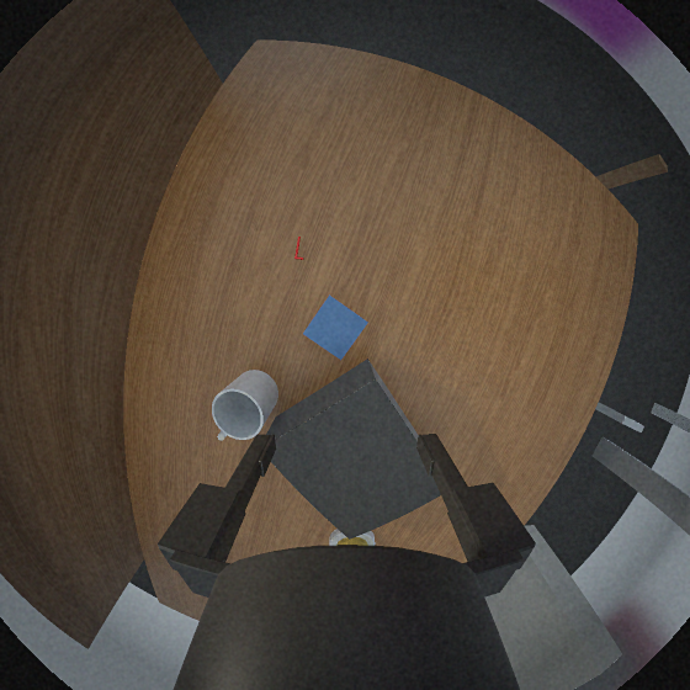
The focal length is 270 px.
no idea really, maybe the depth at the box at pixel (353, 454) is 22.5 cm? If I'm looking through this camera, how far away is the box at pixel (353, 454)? The depth of the box at pixel (353, 454) is 31 cm.
